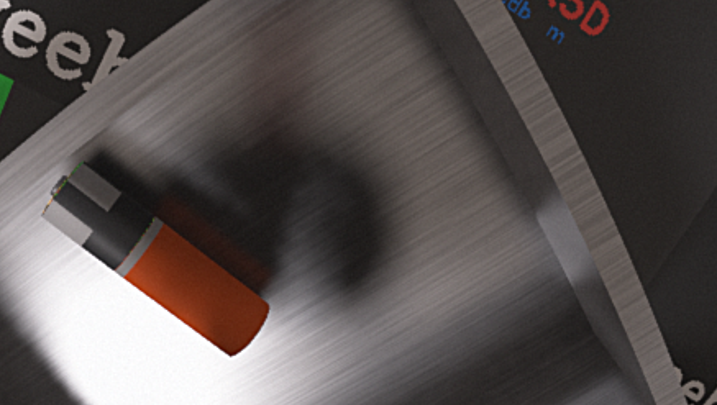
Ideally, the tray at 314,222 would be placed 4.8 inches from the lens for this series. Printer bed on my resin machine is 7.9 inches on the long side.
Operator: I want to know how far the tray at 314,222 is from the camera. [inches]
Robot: Approximately 5.8 inches.
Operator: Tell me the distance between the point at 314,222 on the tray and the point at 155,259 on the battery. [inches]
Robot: Approximately 1.4 inches.
